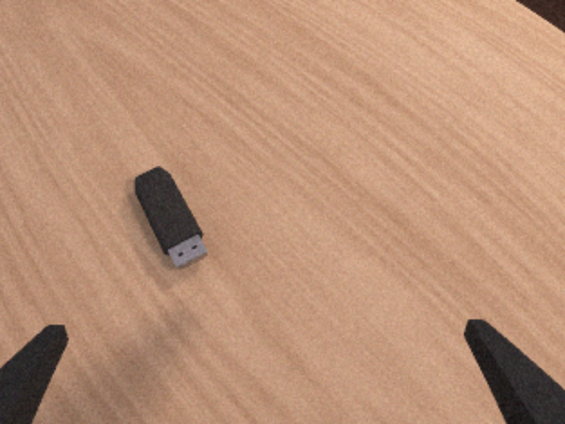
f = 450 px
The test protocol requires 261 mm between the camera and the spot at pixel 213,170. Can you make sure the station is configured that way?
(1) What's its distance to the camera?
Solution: The camera is separated from the spot at pixel 213,170 by 203 mm.
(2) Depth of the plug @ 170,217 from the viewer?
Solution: The camera is separated from the plug @ 170,217 by 181 mm.
